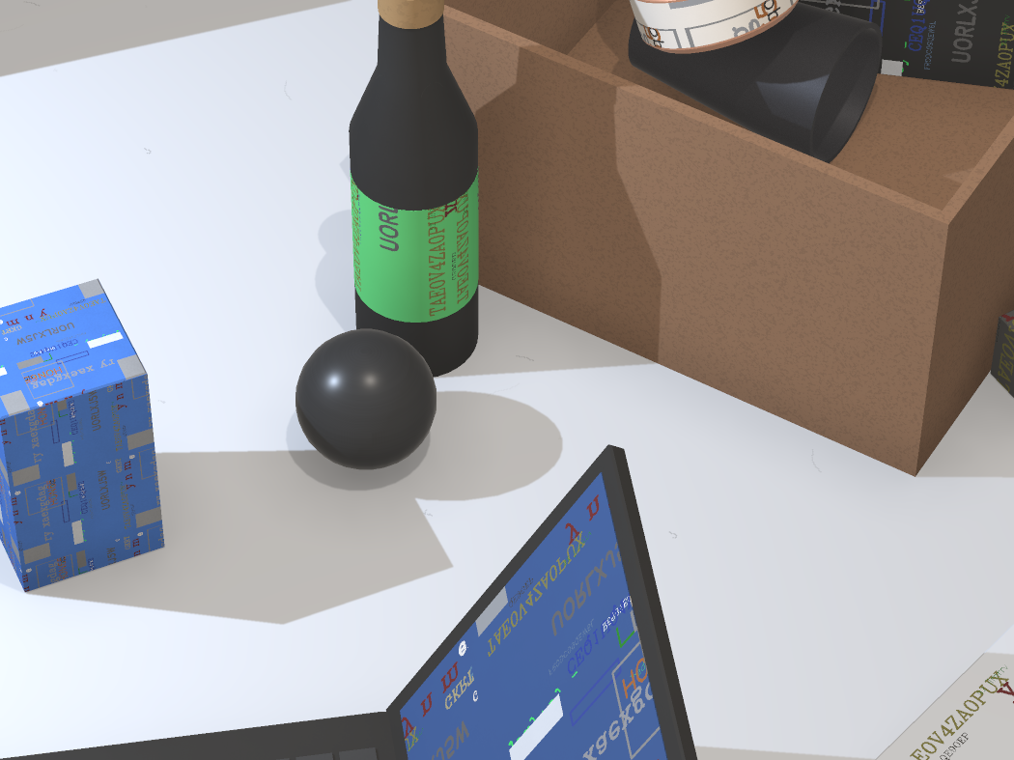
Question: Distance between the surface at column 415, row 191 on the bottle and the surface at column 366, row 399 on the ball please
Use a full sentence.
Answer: From the surface at column 415, row 191 on the bottle to the surface at column 366, row 399 on the ball it is 0.1 metres.

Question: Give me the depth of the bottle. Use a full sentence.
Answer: The bottle has a depth from the camera of 1.67 metres.

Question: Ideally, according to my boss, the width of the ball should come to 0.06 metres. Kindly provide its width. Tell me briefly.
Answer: Measured across, the ball comes to 0.07 metres.

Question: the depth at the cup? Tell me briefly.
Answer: The scene depth at the cup is 1.83 metres.

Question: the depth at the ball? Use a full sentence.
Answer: The z-distance from the camera to the ball is 1.68 metres.

